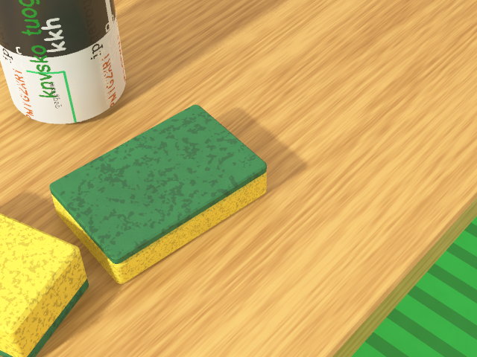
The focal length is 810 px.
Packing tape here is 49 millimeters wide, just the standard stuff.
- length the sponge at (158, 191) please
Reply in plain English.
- The span of the sponge at (158, 191) along its longest direction is 104 millimeters.
